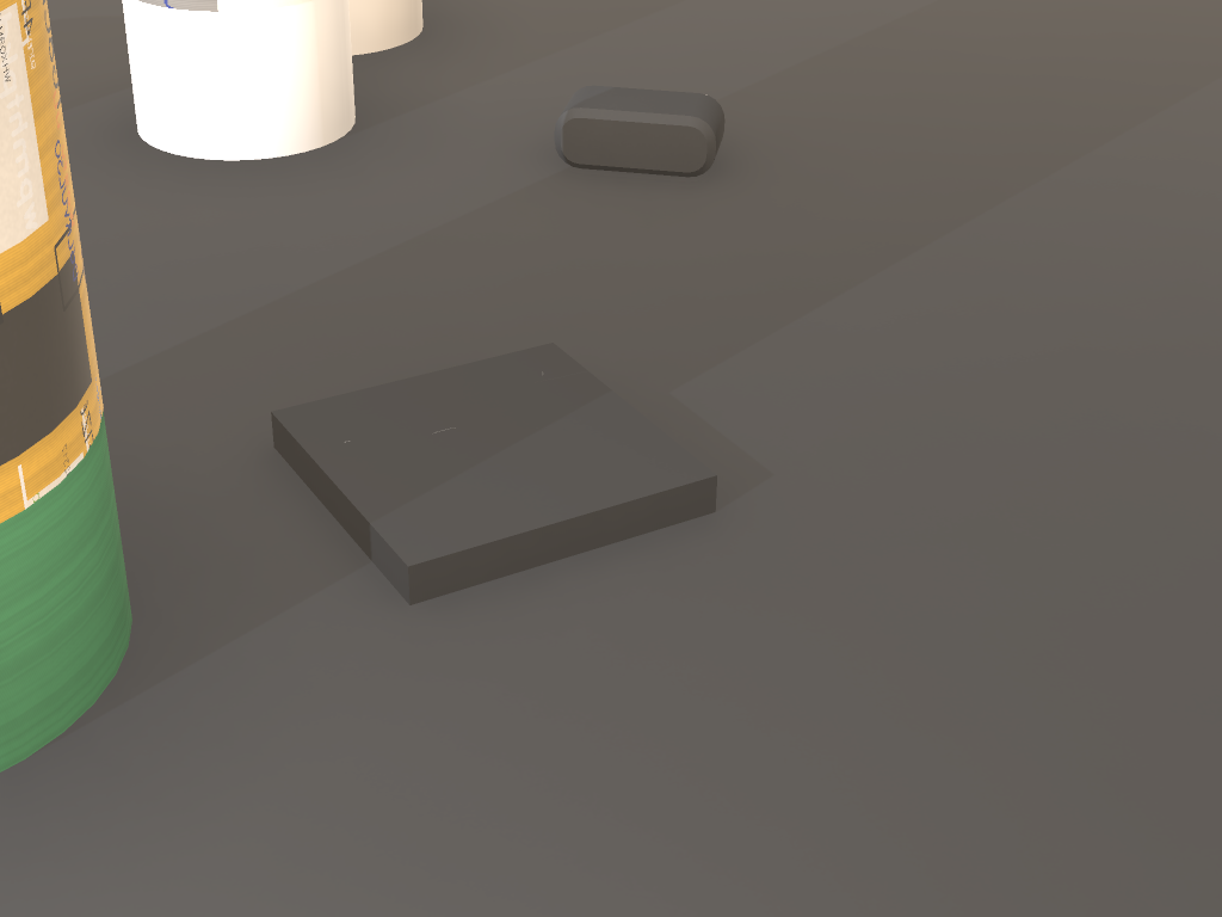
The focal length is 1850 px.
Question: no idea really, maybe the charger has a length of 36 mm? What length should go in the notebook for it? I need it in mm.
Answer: Approximately 43 mm.

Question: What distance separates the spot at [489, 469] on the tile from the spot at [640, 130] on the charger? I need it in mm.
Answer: Approximately 169 mm.

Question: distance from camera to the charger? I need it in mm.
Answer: Approximately 479 mm.

